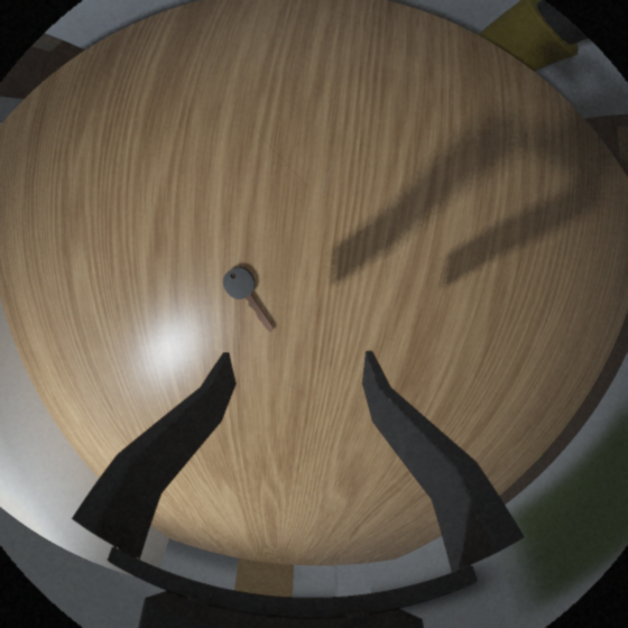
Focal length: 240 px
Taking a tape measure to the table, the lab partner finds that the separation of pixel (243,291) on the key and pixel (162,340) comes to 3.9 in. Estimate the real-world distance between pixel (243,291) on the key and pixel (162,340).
It comes to 3.9 in.

